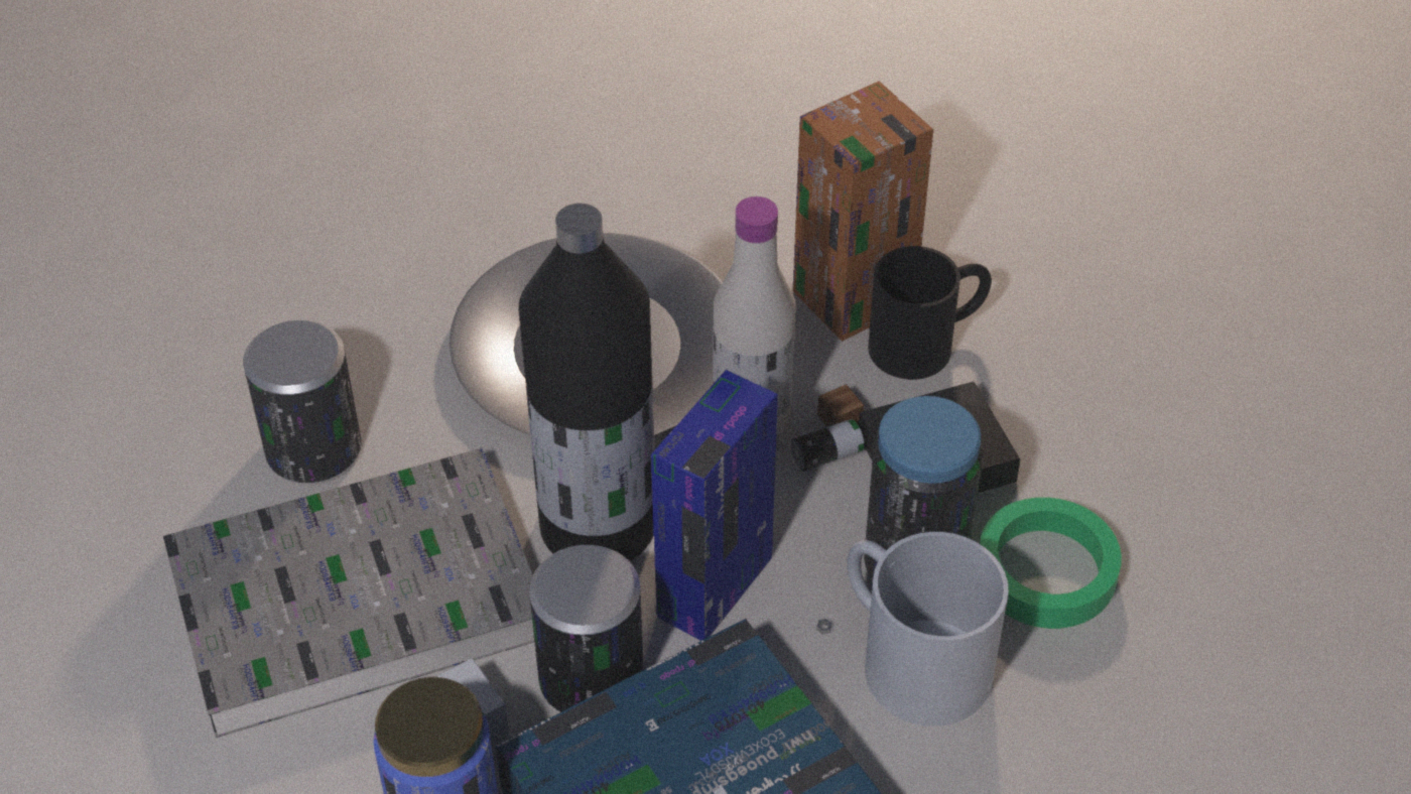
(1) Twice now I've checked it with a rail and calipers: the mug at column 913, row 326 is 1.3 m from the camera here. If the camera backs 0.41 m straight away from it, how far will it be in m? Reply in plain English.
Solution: Going by the figure you gave, it's 1.71 m.
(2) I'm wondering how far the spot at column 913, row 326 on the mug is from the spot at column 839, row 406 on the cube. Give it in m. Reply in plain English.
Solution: Straight line: 0.07 m.
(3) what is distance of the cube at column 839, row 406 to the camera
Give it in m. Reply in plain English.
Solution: That's 1.29 m.
